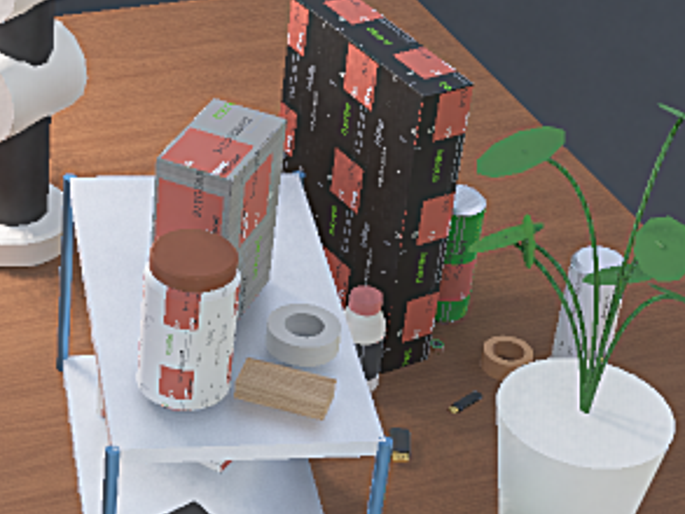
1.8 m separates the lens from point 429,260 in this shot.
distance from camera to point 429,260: 1.8 m
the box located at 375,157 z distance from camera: 1.8 m
